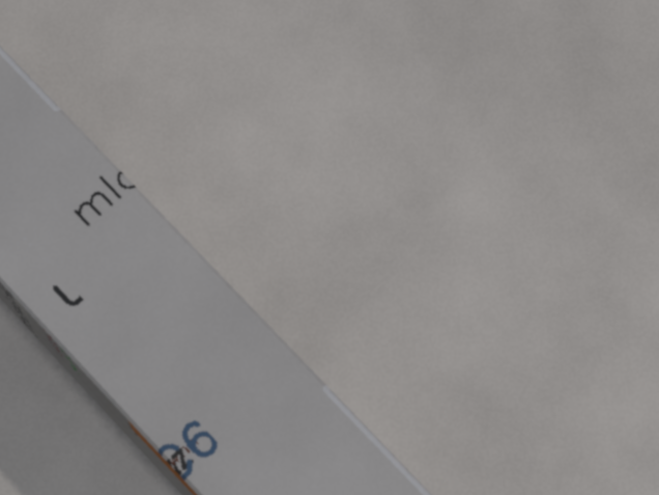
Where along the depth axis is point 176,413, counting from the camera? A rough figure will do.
47 cm
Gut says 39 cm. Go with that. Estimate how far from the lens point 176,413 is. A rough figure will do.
47 cm
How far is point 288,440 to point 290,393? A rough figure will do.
1 cm
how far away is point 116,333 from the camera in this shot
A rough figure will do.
47 cm
